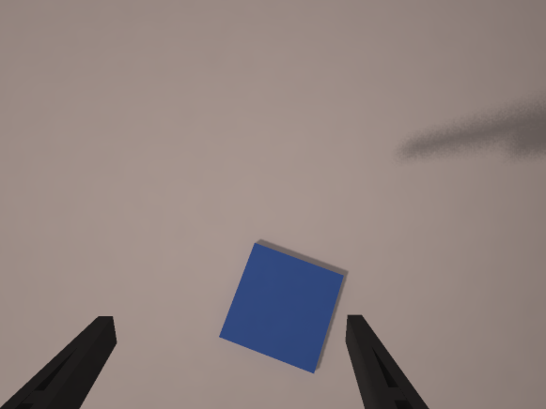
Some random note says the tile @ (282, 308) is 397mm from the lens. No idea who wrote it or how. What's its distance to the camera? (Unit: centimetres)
20.2
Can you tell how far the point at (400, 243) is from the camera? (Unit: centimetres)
21.6
